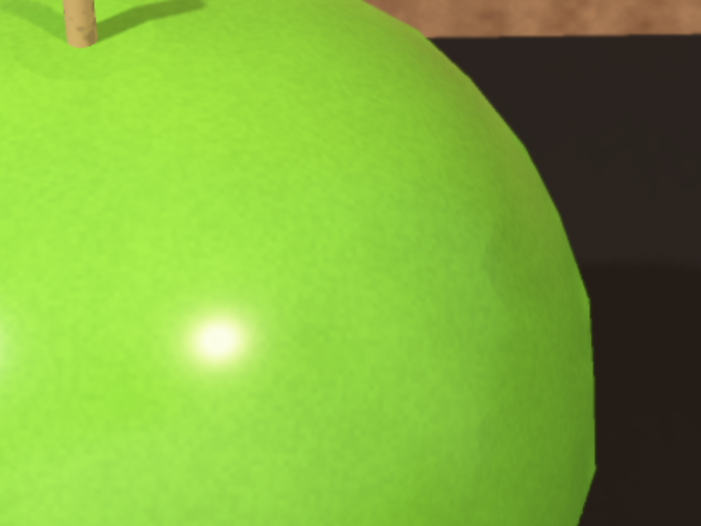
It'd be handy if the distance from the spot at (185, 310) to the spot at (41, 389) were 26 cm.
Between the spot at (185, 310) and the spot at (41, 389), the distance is 1.3 cm.
